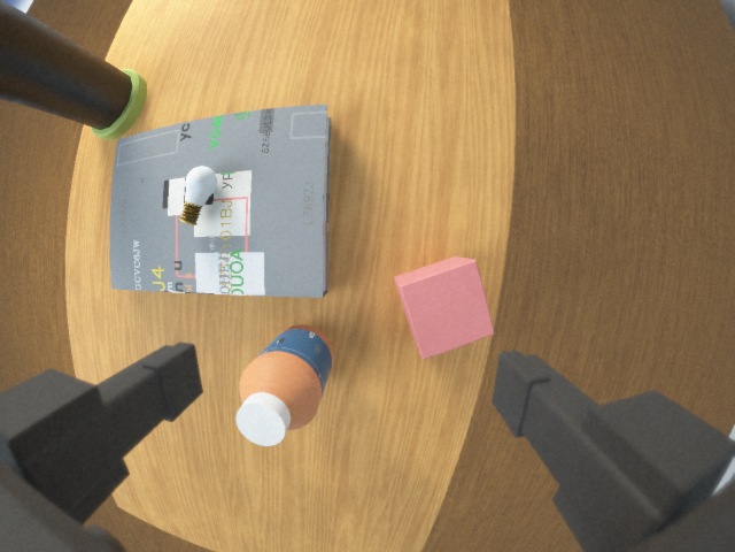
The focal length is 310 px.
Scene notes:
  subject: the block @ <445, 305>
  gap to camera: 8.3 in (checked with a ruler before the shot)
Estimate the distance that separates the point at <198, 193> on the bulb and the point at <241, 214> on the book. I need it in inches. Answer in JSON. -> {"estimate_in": 1.6}
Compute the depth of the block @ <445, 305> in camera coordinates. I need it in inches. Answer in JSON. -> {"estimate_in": 8.3}
